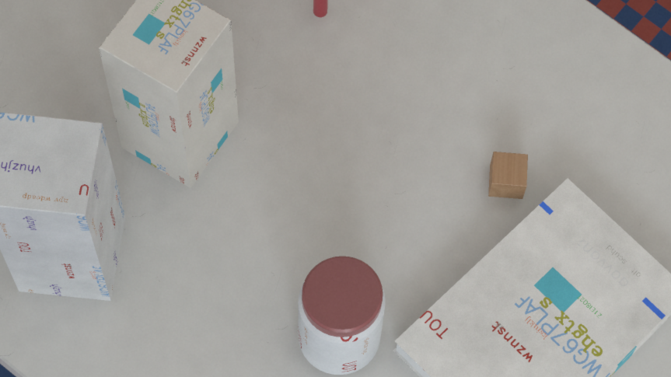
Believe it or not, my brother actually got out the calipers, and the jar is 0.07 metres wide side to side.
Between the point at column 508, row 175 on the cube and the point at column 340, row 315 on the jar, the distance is 0.24 metres.
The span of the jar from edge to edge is 0.07 metres.
